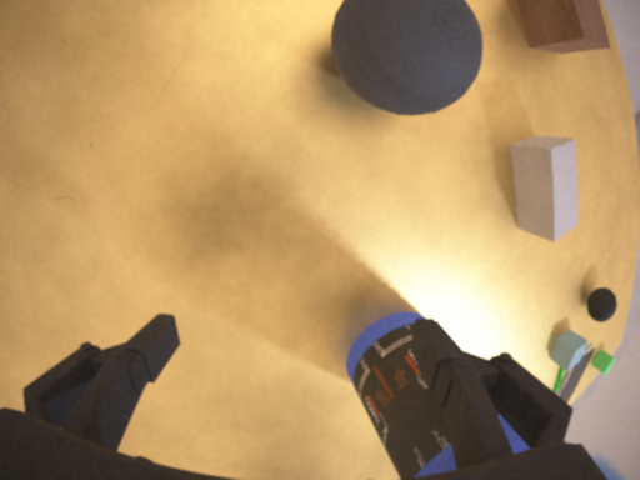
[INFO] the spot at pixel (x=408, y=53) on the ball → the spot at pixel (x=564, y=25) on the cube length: 159 mm.
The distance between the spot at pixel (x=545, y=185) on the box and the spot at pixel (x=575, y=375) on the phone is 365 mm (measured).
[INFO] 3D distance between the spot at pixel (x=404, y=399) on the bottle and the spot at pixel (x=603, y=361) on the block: 481 mm.
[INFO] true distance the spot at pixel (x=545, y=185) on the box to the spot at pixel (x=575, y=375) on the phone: 365 mm.
